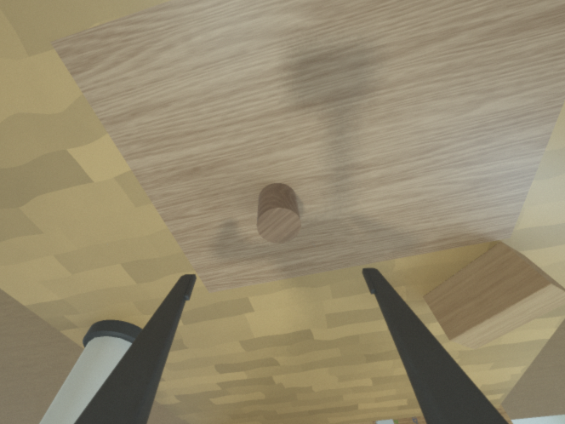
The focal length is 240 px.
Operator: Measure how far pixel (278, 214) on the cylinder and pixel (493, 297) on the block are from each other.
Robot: Roughly 0.27 meters.
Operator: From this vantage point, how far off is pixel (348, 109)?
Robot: Roughly 0.206 meters.
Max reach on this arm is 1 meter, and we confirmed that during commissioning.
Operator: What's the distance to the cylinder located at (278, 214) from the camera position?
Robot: Somewhere near 0.208 meters.
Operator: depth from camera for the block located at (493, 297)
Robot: Its depth is about 0.283 meters.
